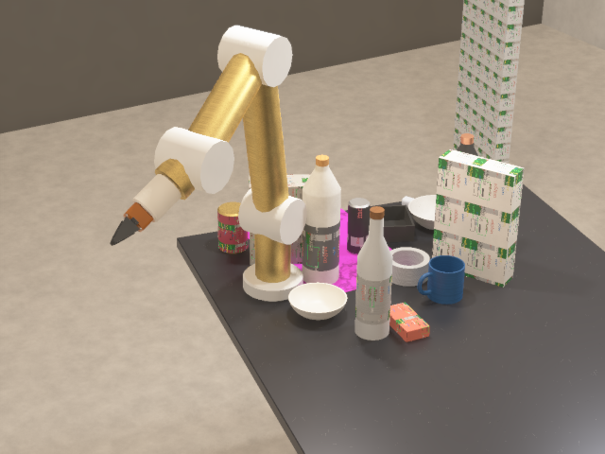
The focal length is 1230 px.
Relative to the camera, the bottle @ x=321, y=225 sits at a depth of 2.82 m.
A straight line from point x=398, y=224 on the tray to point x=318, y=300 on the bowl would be 0.44 m long.
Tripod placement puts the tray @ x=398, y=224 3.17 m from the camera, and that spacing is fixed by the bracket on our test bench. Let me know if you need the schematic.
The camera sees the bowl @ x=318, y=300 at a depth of 2.83 m.
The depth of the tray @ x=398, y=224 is 3.17 m.
